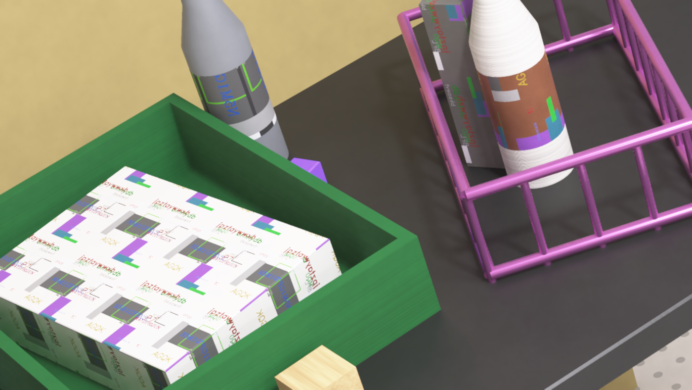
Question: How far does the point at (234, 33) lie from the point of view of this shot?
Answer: roughly 2.05 meters

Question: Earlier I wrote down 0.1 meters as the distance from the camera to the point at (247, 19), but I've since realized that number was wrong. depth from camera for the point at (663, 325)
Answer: roughly 1.78 meters

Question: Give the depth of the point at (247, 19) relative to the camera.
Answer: roughly 2.54 meters

